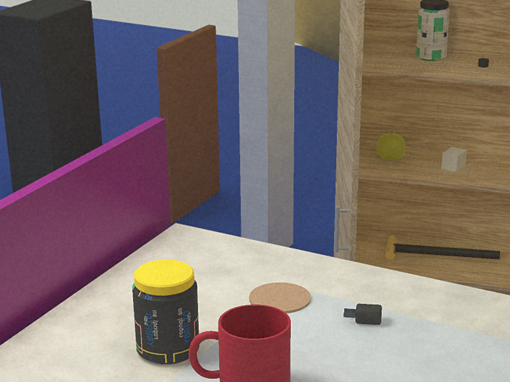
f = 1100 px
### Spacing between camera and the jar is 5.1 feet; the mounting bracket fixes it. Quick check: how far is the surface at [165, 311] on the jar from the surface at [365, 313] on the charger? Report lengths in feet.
It comes to 1.1 feet.

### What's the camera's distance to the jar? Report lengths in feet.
Depth: 5.1 feet.

